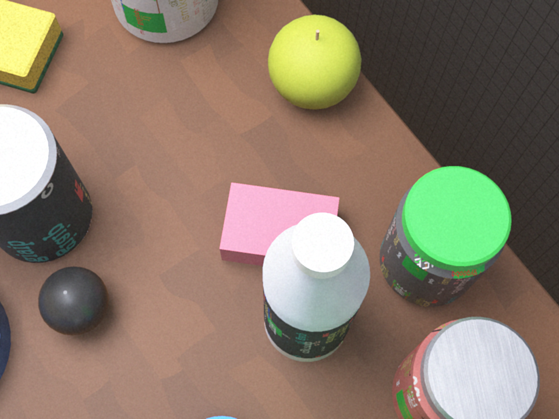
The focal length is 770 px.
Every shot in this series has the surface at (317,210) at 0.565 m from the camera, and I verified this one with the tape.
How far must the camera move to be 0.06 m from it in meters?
0.505 m
